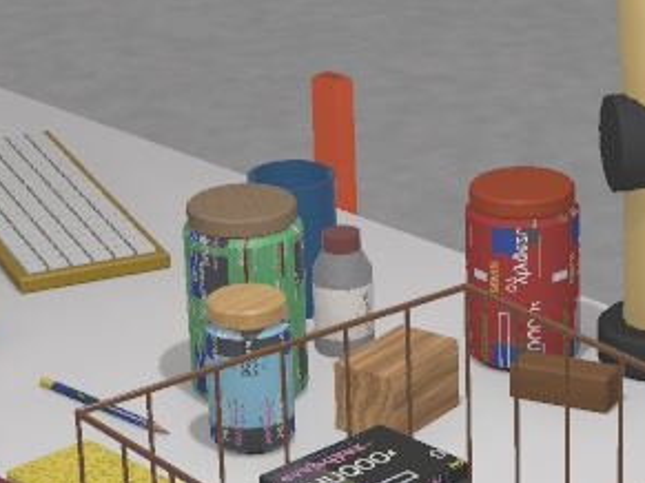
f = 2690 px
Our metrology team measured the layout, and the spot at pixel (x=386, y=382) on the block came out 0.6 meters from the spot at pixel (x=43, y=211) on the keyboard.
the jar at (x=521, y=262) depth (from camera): 2.2 meters
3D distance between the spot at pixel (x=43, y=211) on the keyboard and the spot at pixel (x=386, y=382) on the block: 0.6 meters
